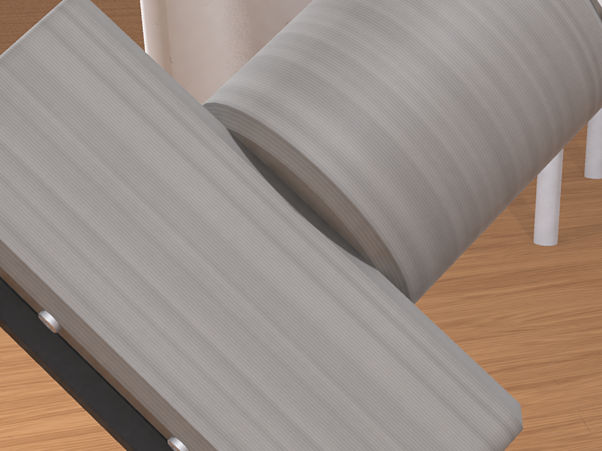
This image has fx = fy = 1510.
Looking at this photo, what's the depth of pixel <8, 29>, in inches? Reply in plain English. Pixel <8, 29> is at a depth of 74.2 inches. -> The depth is 74.2 inches.
